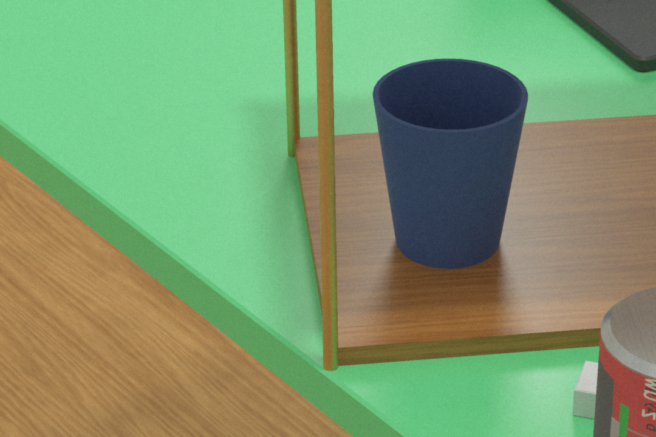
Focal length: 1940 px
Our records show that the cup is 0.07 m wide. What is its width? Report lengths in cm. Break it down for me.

Physical span: about 7.0 cm (as stated)
Answer: 7.0 cm
